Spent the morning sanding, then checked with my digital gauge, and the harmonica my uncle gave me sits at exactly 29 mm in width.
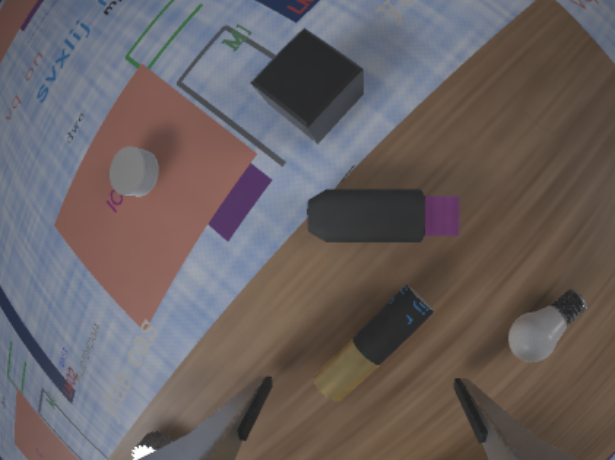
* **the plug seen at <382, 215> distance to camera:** 103 mm.
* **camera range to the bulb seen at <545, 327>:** 93 mm.
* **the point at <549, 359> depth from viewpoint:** 108 mm.
